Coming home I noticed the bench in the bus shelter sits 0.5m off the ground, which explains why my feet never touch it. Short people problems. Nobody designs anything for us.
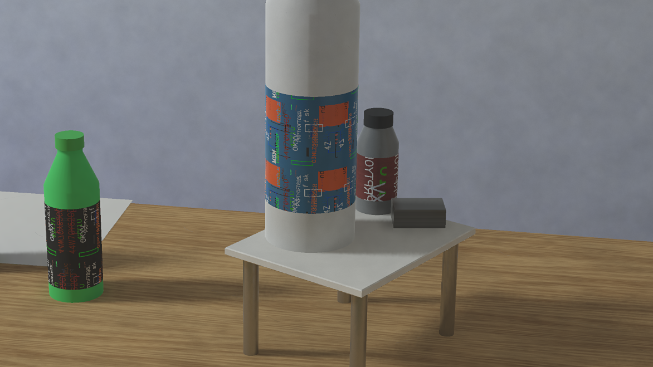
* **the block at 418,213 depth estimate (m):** 1.5
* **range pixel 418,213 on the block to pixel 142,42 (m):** 0.8
